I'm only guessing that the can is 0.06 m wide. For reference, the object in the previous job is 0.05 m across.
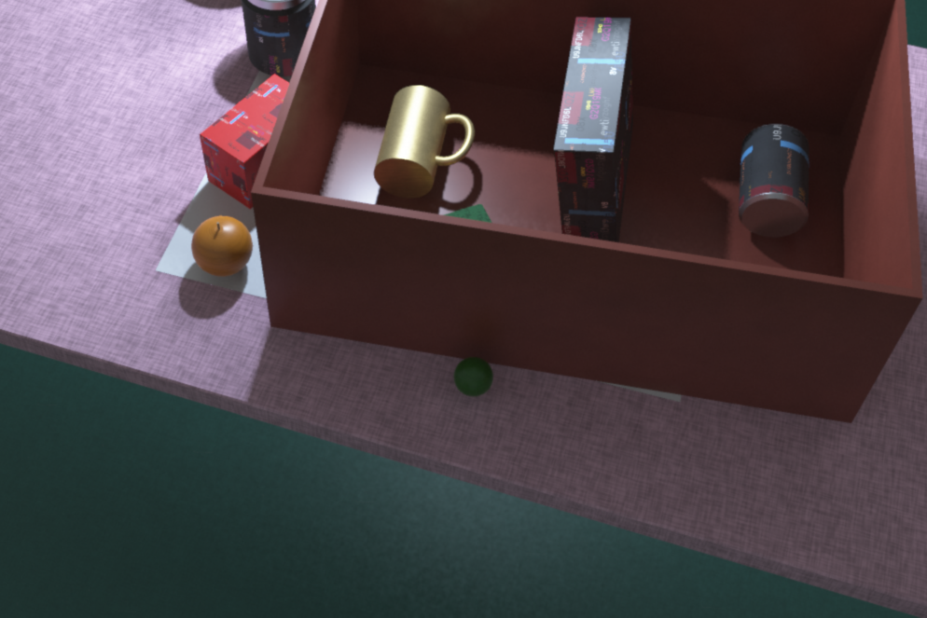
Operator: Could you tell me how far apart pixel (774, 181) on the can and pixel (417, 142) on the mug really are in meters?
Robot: 0.39
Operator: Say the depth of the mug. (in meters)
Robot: 1.4
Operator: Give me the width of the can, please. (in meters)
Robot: 0.07
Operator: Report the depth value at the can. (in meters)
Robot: 1.37
